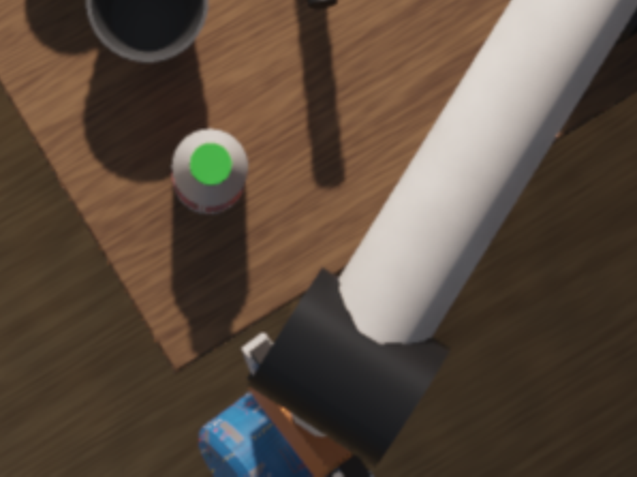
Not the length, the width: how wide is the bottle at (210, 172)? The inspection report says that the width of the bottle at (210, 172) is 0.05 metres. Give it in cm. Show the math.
Real span = 5.0 cm (given)
Answer: 5.0 cm
